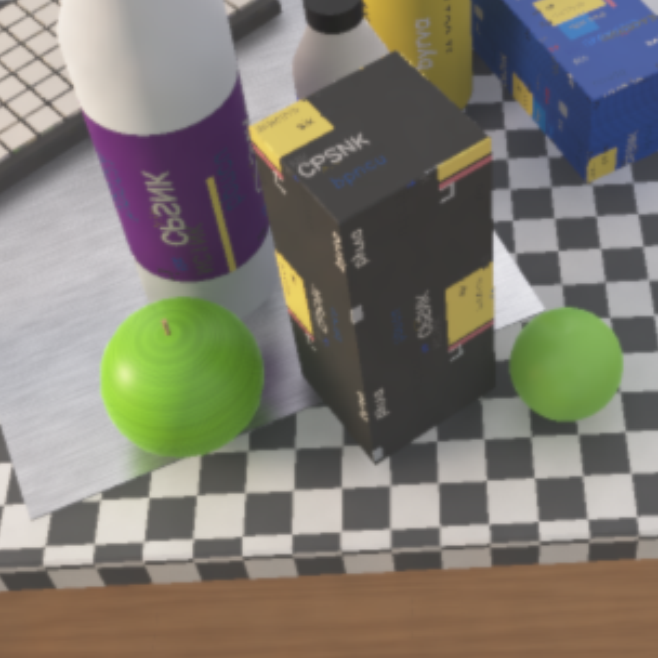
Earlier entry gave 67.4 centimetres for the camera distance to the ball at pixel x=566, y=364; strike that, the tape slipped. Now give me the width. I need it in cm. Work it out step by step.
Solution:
Distance ≈ 67.1 cm
Endpoints: (511, 364), (622, 364)
Span in pixels = 622 - 511 = 111 px
Focal length ≈ 1370 px
Actual span = distance * span in pixels / focal length = 67.1 * 111 / 1370 = 5.4 cm
